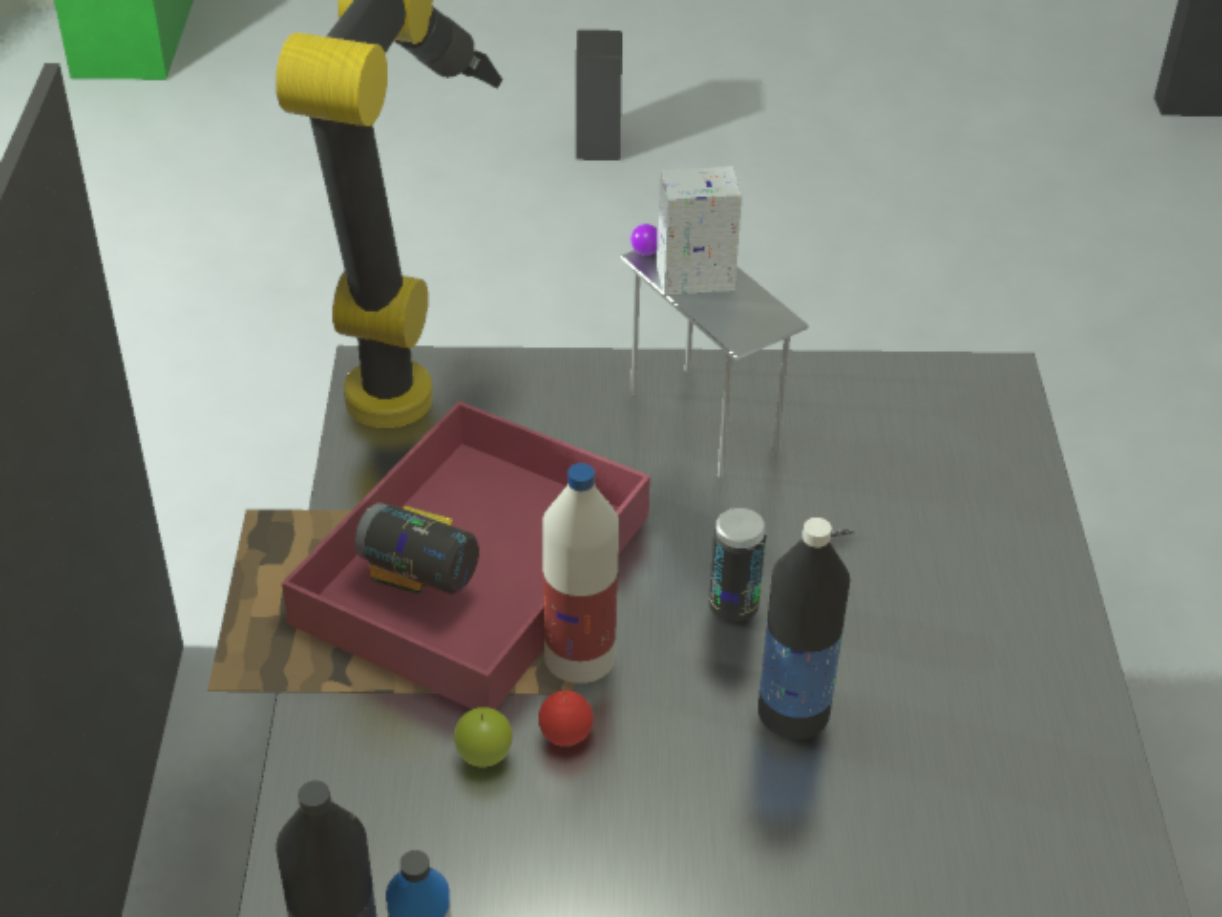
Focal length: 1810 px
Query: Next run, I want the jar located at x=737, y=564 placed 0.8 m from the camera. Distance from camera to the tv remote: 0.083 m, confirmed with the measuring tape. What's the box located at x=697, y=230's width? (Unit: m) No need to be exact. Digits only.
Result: 0.1
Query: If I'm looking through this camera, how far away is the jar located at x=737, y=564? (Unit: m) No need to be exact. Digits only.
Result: 2.2
